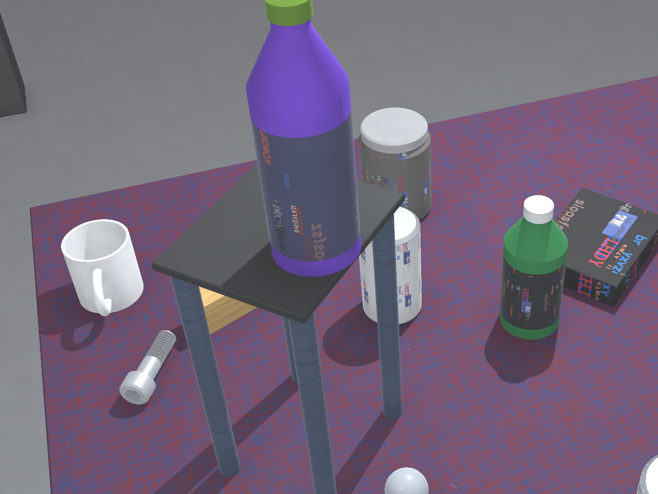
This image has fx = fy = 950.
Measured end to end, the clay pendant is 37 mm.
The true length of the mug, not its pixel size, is 106 mm.
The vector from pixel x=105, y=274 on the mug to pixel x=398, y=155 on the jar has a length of 350 mm.
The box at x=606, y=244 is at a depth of 1095 mm.
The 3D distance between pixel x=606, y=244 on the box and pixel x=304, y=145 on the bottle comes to 551 mm.
